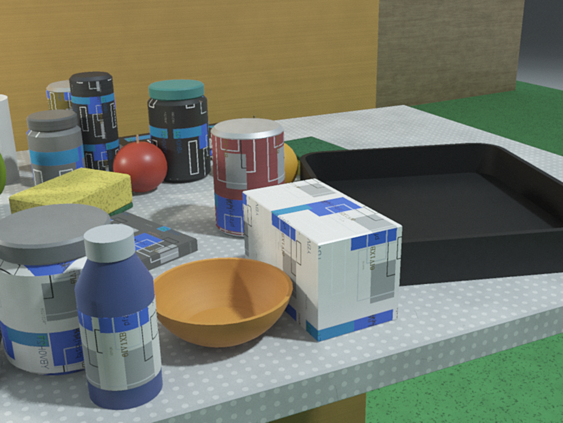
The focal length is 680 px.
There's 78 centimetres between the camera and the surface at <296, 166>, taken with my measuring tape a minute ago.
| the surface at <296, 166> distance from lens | 78 centimetres |
